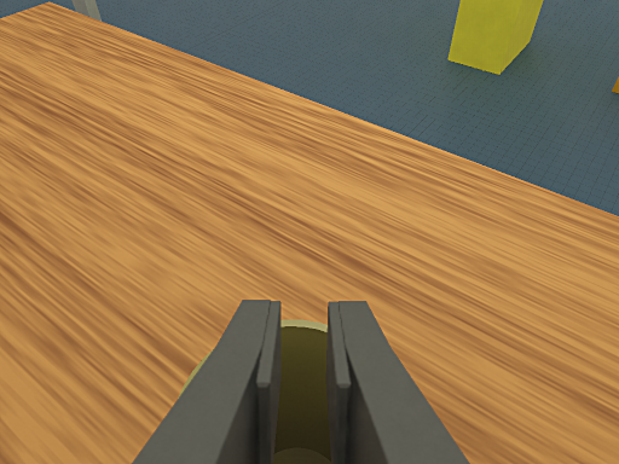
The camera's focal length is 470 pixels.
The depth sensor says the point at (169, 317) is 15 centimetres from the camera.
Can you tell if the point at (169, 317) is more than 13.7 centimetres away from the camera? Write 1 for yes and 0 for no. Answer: 1
